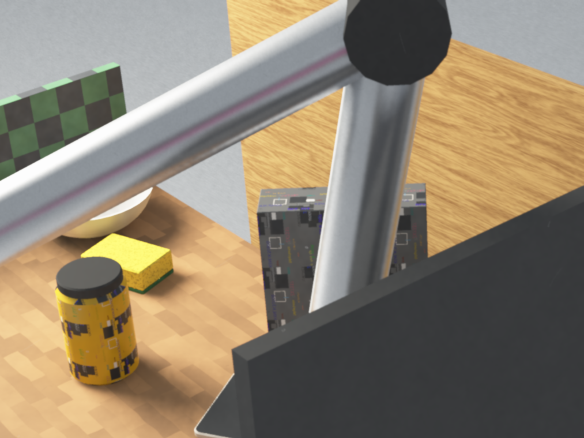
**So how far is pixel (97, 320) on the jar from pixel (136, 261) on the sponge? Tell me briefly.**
Roughly 0.26m in a straight line.

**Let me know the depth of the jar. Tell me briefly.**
The camera is 1.68m from the jar.

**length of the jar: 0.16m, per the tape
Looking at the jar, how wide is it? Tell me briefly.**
0.09m wide.

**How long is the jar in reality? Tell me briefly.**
The stated value is 0.16m.

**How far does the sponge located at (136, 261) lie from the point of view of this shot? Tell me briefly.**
The depth is 1.93m.

